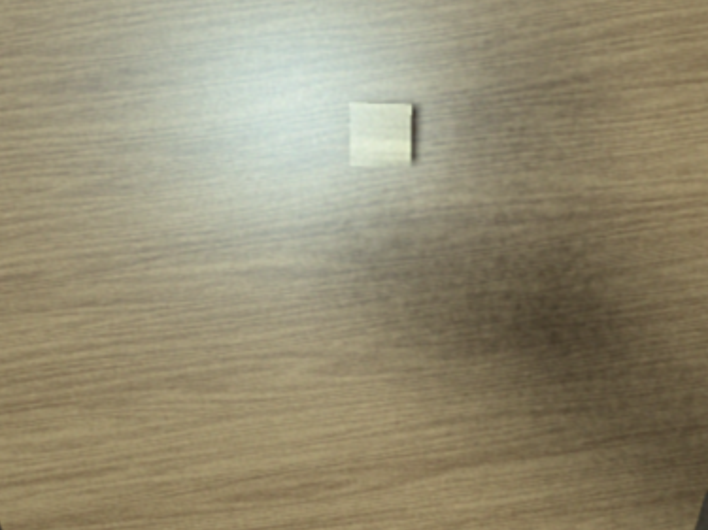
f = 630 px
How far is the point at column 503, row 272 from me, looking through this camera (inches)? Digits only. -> 13.1
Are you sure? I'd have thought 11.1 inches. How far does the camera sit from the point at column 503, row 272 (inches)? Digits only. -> 13.1
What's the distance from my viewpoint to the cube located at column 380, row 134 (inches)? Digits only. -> 11.5
